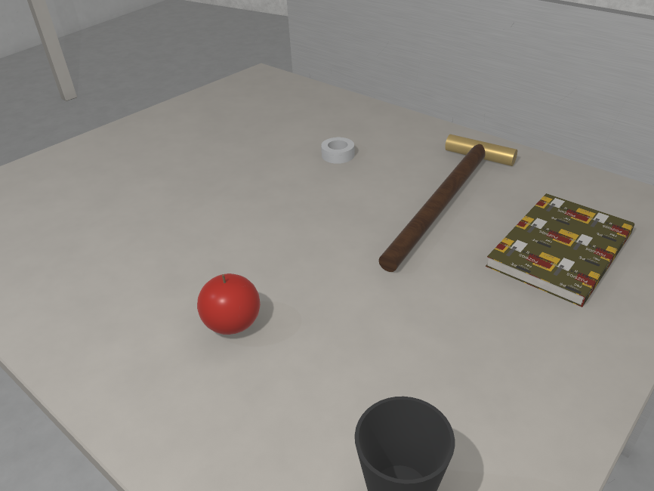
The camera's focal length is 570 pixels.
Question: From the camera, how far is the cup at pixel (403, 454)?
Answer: Approximately 47.9 cm

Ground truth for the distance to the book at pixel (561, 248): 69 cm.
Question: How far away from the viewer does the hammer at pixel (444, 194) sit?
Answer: Approximately 78.1 cm

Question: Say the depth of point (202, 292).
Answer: Approximately 59.9 cm

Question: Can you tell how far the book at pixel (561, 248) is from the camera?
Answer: 69 cm

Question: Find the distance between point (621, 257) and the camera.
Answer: Approximately 69.5 cm

